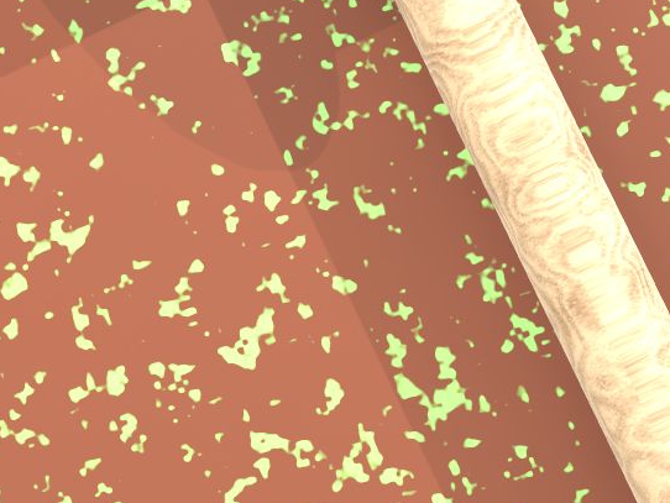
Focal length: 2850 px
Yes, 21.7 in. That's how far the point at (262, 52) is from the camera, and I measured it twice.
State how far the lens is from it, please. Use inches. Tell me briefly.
The camera depth at the point at (262, 52) is 21.7 in.

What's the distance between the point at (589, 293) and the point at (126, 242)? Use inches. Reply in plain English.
Straight-line distance, the point at (589, 293) to the point at (126, 242): 3.6 in.

